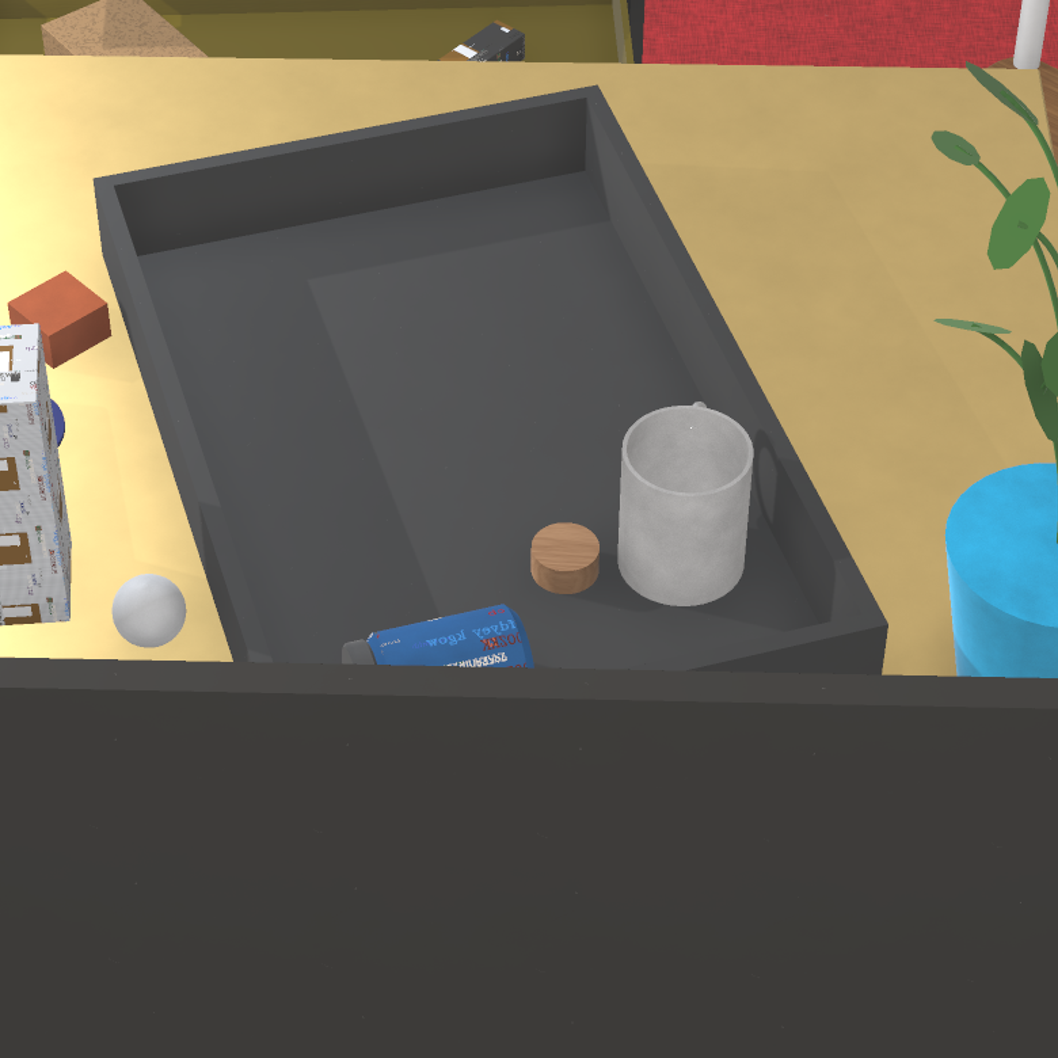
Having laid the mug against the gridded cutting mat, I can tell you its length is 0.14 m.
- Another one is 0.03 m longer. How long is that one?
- 0.17 m
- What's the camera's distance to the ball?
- Approx. 2.03 m
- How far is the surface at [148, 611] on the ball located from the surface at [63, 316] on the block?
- Approx. 0.33 m
